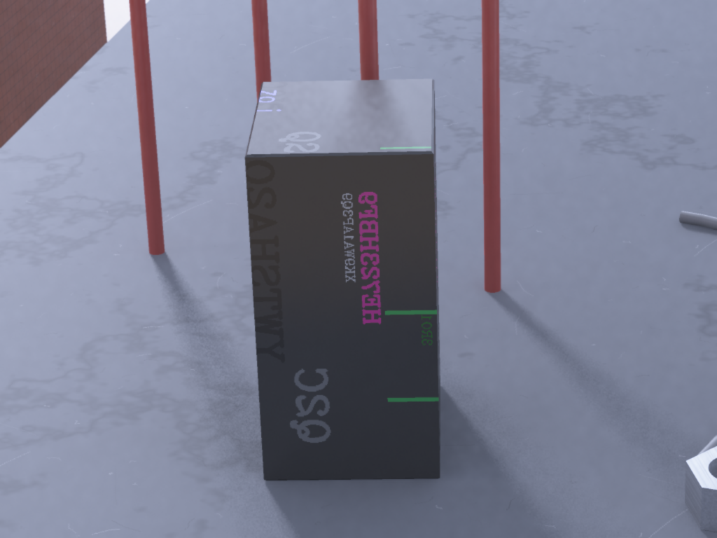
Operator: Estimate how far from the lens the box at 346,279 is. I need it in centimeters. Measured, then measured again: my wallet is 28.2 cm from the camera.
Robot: 74.8 cm.
